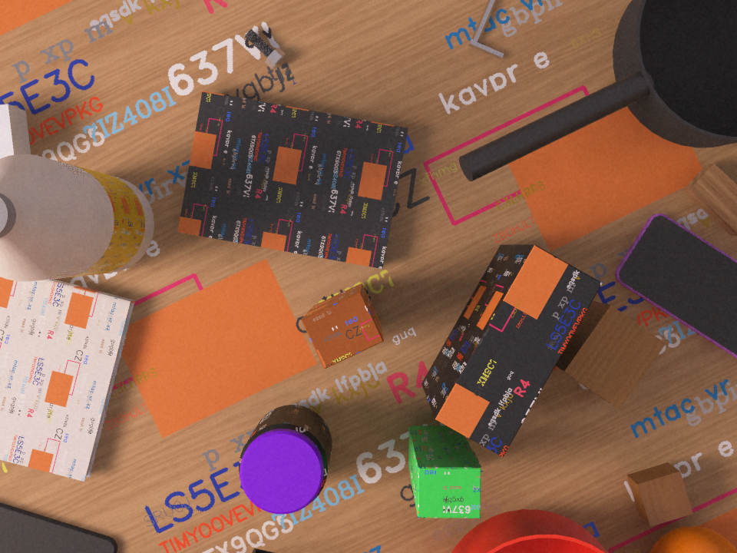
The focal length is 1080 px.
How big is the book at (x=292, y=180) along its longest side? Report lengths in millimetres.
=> 184 millimetres.
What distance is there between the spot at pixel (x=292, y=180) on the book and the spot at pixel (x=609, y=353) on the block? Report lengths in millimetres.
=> 311 millimetres.
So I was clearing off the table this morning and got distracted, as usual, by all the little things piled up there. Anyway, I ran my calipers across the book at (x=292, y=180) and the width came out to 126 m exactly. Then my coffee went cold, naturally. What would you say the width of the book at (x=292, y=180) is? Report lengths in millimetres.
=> It looks closer to 126 millimetres, so I'd double-check that 126 m.
